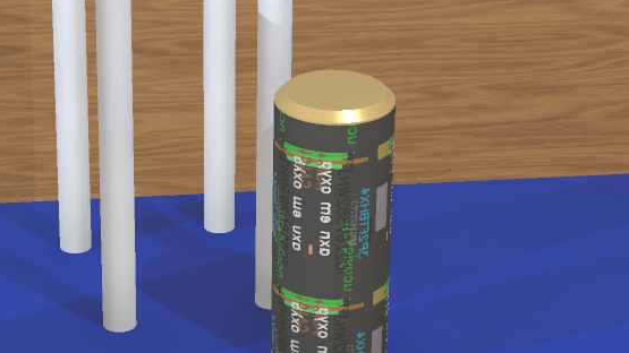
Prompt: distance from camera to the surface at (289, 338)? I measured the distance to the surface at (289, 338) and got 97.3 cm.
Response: 97.3 cm

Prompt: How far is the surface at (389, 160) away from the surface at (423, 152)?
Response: 37.1 cm

